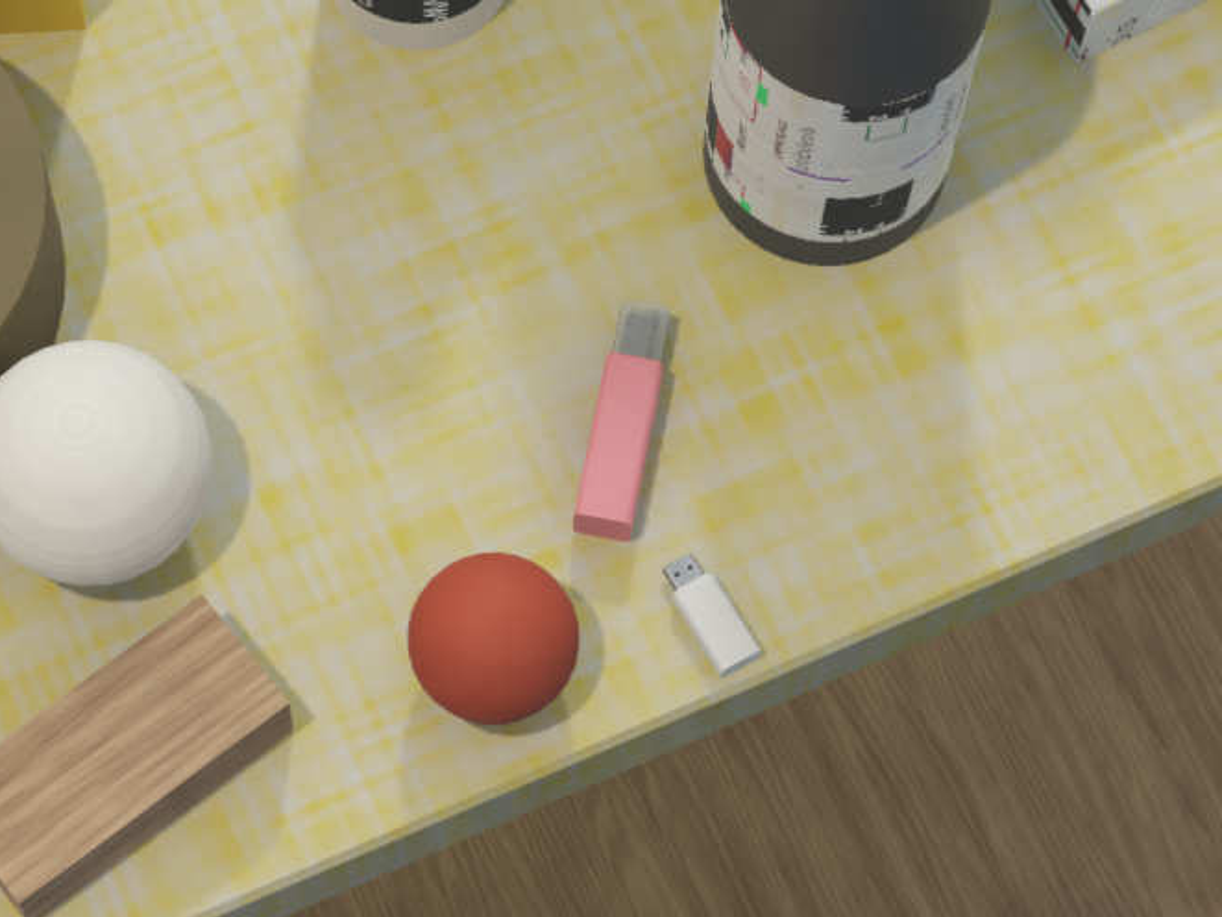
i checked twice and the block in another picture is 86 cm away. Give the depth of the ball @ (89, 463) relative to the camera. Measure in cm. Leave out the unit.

90.6

